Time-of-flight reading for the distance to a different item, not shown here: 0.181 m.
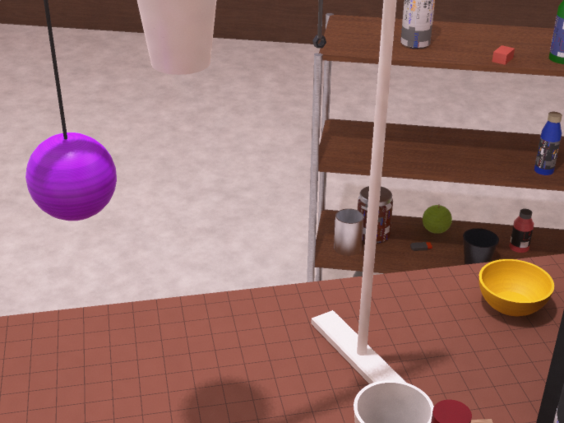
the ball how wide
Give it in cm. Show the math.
Distance ≈ 64.1 cm
Opposite edges: (25, 176), (116, 176)
Size in the image = 116 - 25 = 91 px
Focal length ≈ 860 px
Physical size = distance * size in the image / focal length = 64.1 * 91 / 860 = 6.8 cm
